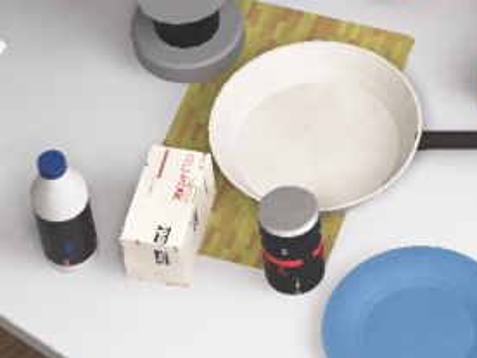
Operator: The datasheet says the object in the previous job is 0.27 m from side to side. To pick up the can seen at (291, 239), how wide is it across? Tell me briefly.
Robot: It measures about 0.06 m.
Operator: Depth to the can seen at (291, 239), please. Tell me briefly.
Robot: It's about 2.65 m away.
